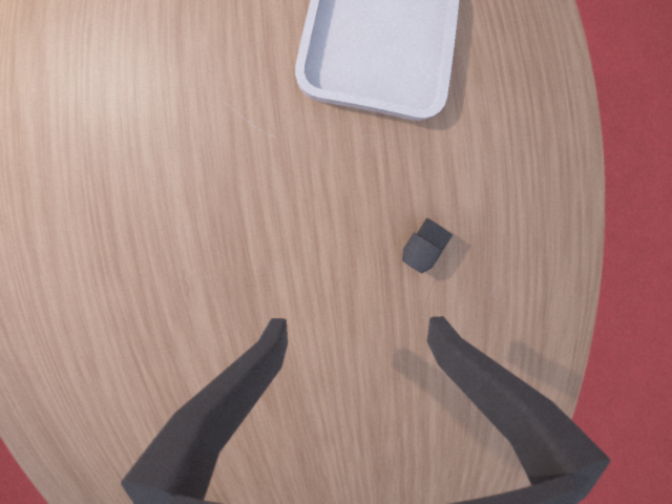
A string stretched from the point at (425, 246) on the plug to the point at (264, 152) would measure 4.3 inches.
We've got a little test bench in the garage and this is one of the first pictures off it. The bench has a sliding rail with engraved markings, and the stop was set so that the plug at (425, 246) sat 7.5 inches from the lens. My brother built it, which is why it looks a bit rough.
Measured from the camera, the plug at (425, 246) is 7.5 inches away.
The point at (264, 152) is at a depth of 7.6 inches.
